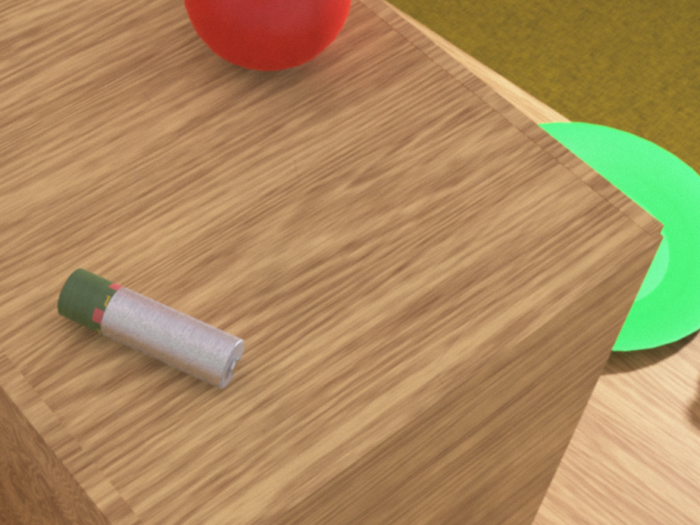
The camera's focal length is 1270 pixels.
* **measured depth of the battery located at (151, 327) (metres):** 0.431
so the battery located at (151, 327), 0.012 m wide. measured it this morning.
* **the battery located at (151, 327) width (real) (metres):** 0.012
